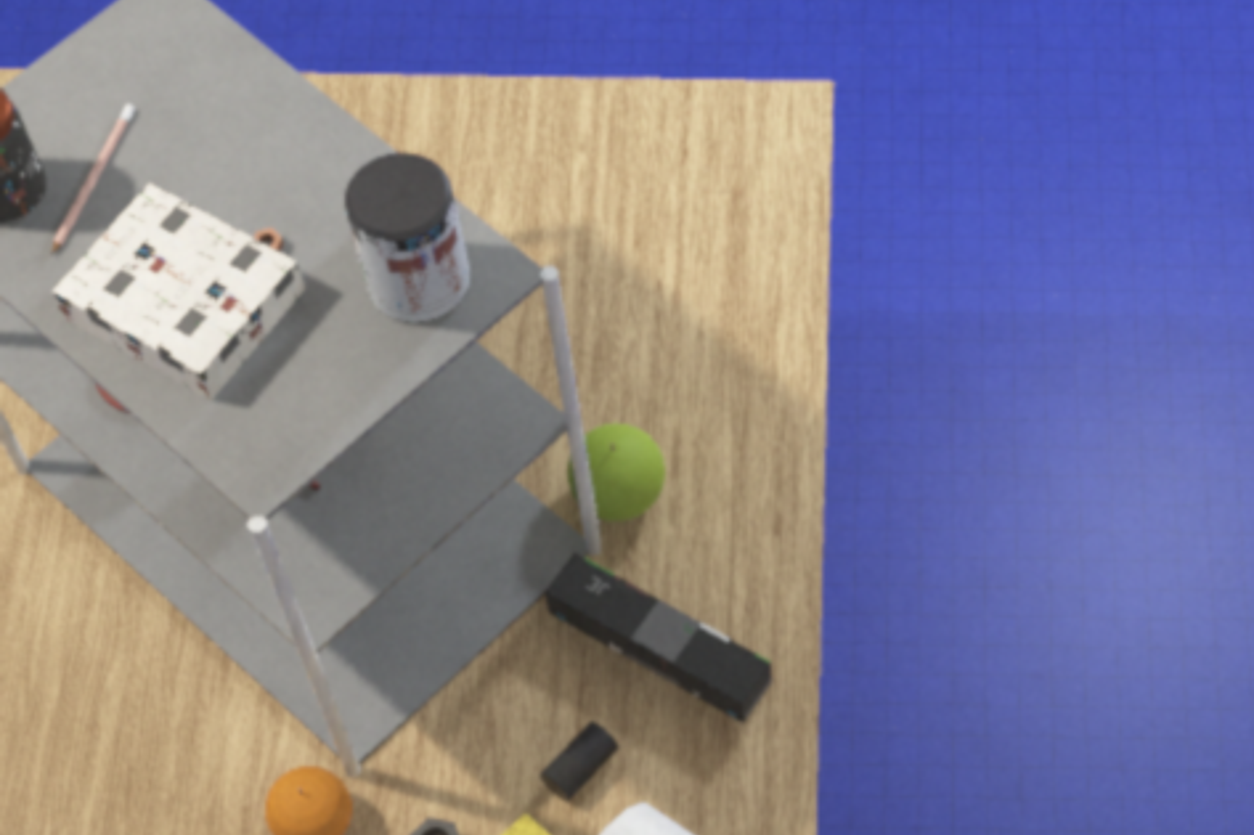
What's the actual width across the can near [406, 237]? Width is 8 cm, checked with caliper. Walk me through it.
Real size = 8.0 cm, as given
So the width is 8.0 cm.
